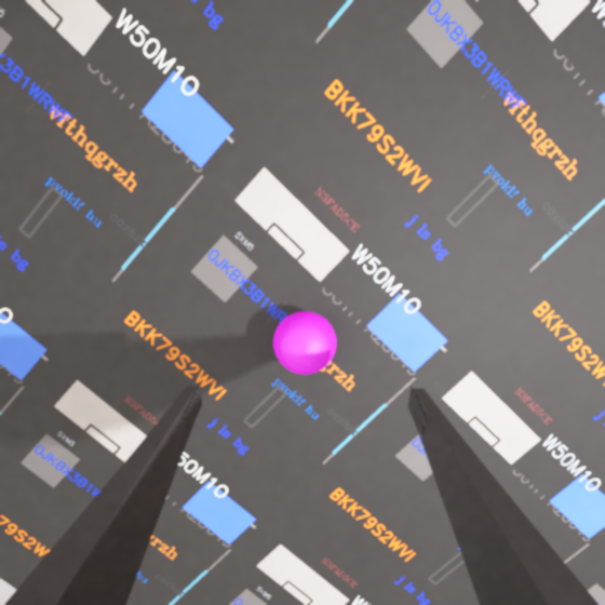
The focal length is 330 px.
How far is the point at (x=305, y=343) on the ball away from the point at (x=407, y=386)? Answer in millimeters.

95 millimetres

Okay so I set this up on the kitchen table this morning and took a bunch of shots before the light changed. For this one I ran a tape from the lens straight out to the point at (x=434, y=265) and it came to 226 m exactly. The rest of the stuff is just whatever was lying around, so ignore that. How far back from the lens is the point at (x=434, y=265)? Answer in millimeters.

Roughly 226 millimetres. The 226 m figure must have the wrong number or unit.

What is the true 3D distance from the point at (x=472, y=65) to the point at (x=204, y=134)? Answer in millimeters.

170 millimetres

